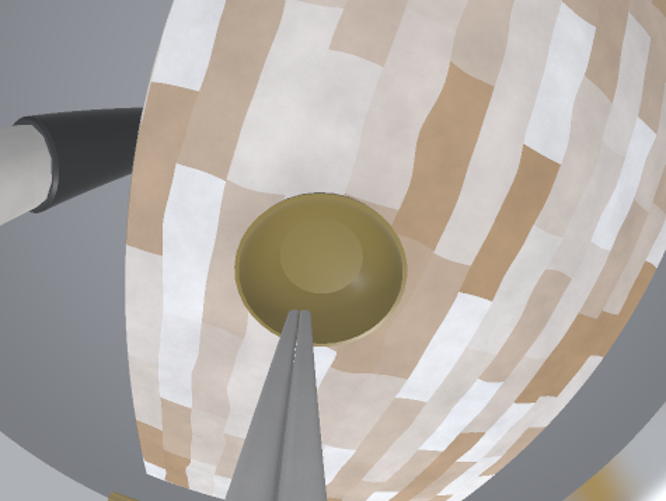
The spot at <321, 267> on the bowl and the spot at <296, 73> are 14 cm apart.
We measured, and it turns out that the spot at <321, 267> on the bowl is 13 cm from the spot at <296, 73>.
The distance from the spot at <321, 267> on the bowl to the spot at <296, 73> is 13 cm.
